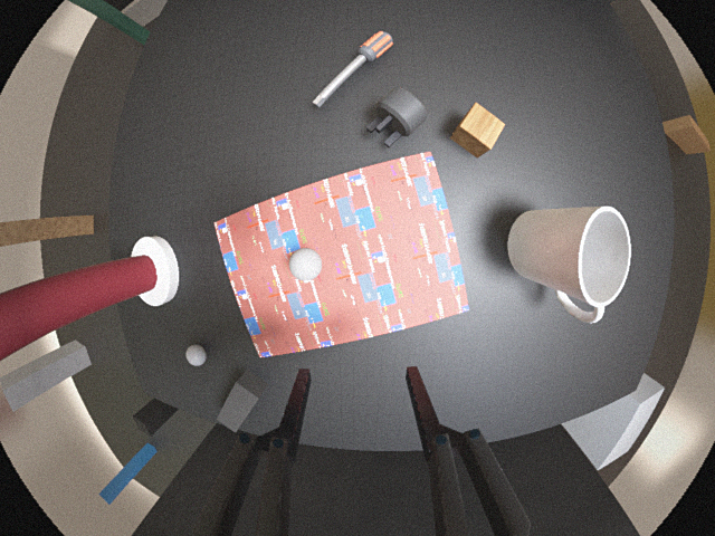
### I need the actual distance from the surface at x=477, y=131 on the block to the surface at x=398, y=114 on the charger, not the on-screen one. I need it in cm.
7.1 centimetres.

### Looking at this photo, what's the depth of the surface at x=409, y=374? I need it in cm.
12.2 centimetres.

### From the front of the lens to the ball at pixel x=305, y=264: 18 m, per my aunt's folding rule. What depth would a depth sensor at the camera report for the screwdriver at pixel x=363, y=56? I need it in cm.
18.3 centimetres.

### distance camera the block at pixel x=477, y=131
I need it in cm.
17.2 centimetres.

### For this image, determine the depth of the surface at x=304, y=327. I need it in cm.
21.9 centimetres.

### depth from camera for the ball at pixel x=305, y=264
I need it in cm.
I think there's been a mix-up: it looks like 18.2 centimetres, not 18 m.

